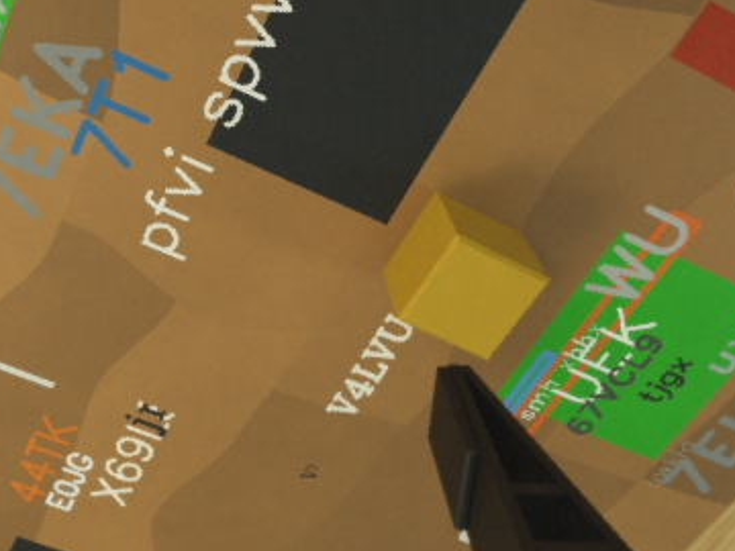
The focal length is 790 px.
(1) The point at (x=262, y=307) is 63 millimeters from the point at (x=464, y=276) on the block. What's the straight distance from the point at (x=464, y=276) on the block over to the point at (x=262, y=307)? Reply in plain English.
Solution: Straight-line distance, the point at (x=464, y=276) on the block to the point at (x=262, y=307): 63 millimeters.
